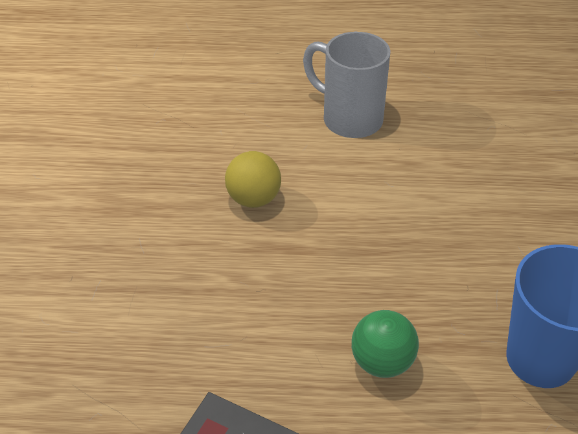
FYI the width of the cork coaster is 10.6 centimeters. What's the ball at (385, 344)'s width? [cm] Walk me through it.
Depth ≈ 65.1 cm
Opposite edges: (361, 320), (408, 367)
Size in the image = √((408 - 361)² + (367 - 320)²) = 66 px
Focal length ≈ 790 px
Actual size = depth · size in the image / focal length = 65.1 · 66 / 790 = 5.4 cm
